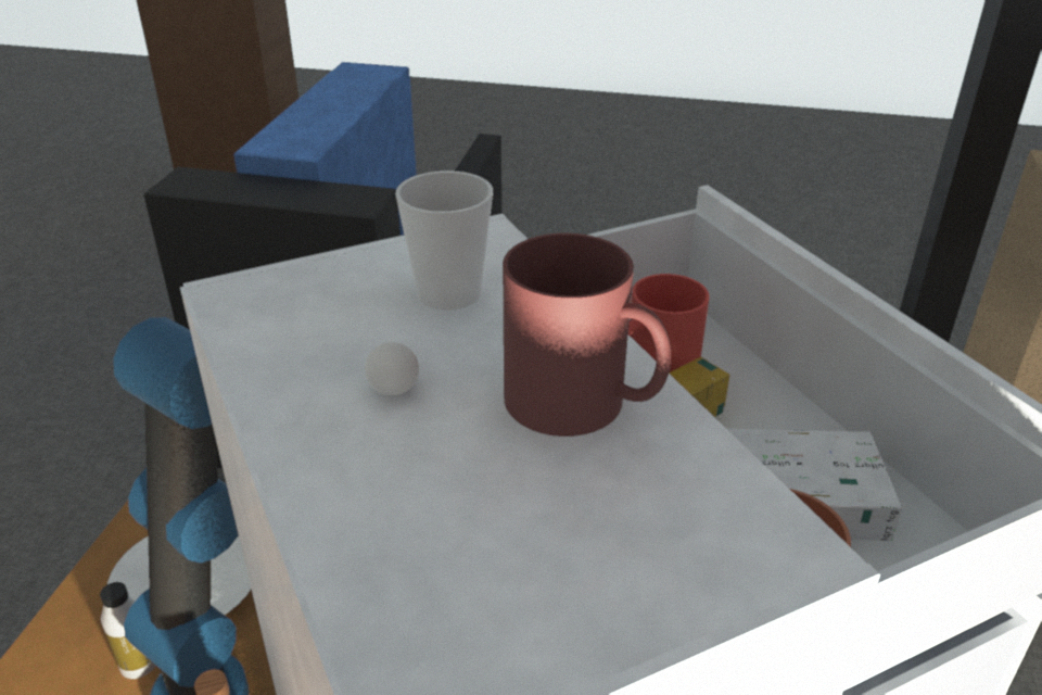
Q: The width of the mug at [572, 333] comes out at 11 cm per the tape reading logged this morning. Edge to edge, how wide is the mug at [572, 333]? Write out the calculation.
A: Physical span ~ 11.0 cm, as given
There's nothing to calculate: the width is 11.0 cm.
